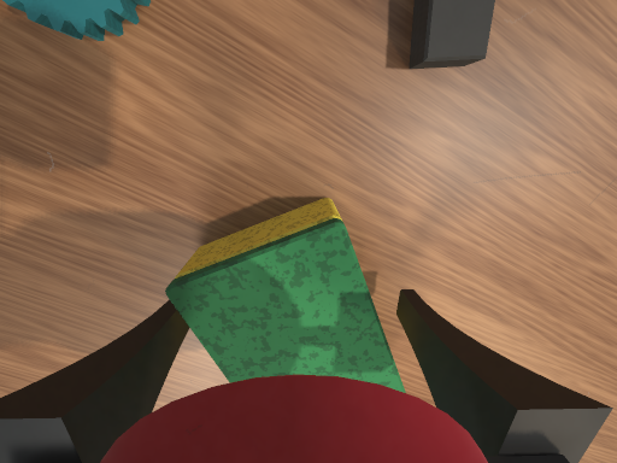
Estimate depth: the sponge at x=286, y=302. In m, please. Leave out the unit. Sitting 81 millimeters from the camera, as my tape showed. 0.081
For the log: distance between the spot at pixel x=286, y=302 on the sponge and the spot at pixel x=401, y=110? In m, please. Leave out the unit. 0.075
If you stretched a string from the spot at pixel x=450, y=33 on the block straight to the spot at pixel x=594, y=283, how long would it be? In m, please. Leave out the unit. 0.13
